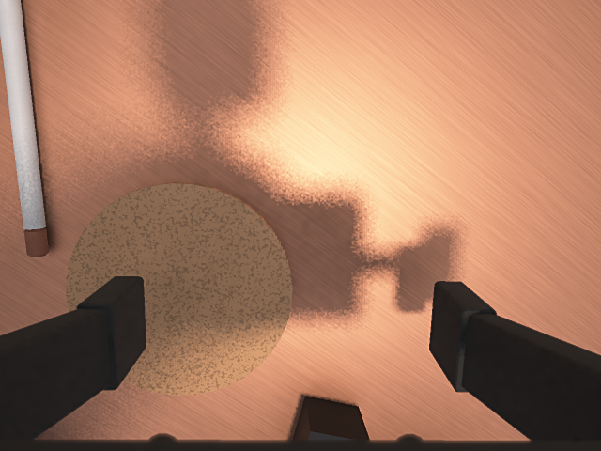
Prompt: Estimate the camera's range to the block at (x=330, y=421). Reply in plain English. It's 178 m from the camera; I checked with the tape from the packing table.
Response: It looks closer to 178 mm, so I'd double-check that 178 m.

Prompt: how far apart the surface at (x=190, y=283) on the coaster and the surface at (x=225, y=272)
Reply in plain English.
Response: Just about 14 mm.

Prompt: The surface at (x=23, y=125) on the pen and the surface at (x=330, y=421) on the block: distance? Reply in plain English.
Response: I get 155 mm.

